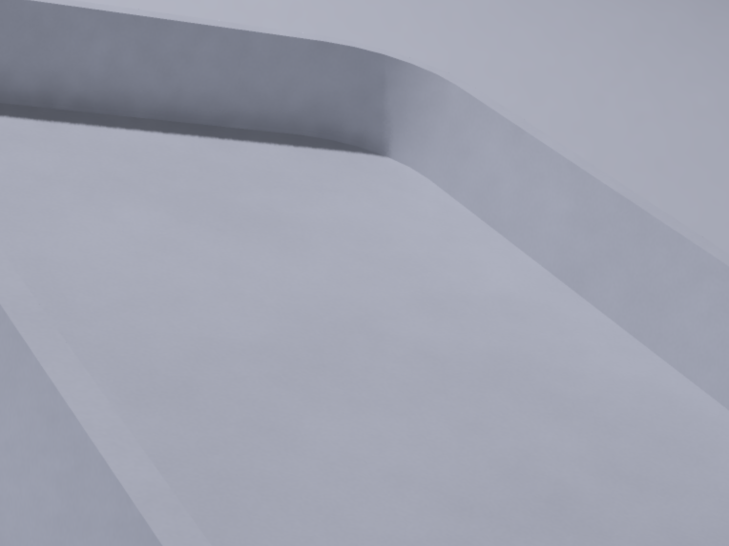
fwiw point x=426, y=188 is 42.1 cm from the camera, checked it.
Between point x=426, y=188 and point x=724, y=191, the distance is 12.8 cm.
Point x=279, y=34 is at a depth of 42 cm.
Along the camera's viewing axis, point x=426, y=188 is 42.1 cm out.
